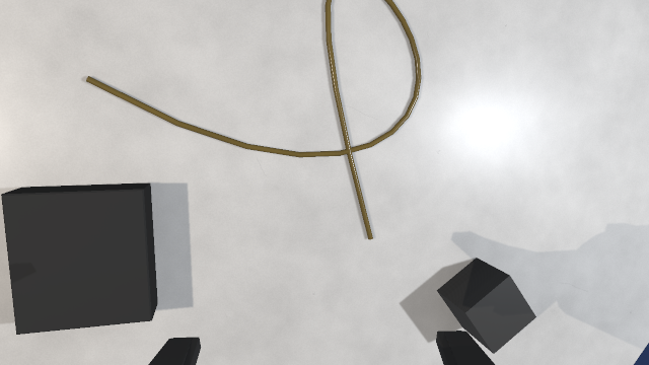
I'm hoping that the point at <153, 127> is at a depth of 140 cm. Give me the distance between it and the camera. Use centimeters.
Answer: 26 cm
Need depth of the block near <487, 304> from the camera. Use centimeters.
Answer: 28 cm
